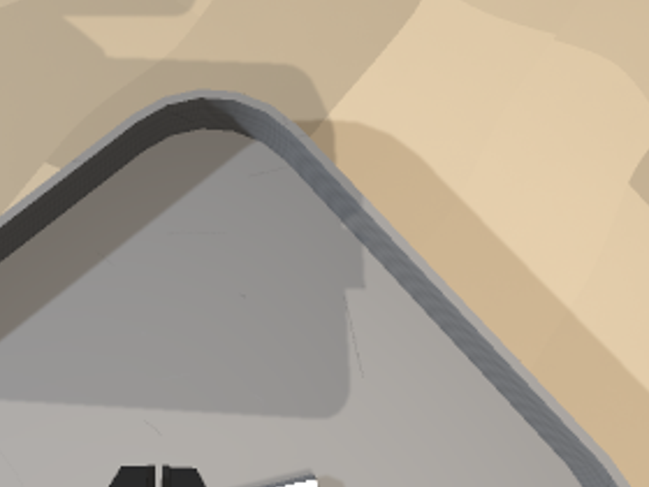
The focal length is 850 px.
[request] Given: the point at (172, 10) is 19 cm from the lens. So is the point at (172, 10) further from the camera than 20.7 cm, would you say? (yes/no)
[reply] no
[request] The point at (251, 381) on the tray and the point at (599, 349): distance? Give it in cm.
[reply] 6.9 cm
